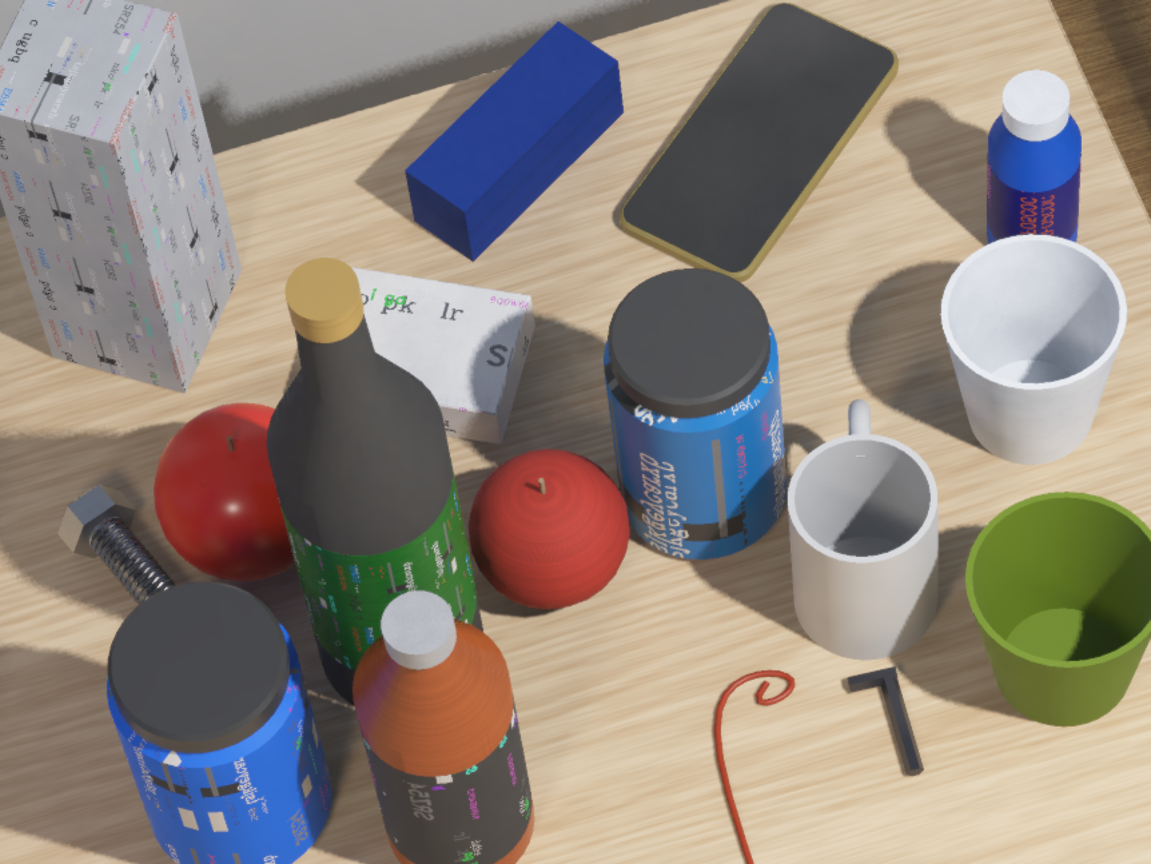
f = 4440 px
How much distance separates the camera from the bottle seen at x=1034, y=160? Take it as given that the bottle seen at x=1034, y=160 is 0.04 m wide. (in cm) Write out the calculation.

Actual size: about 4.0 cm (your figure)
Edge pixels: (988, 157), (1080, 157)
Size in pixels = 1080 - 988 = 92 px
Distance = focal length * actual size / size in pixels = 4440 * 4.0 / 92 = 193.0 cm
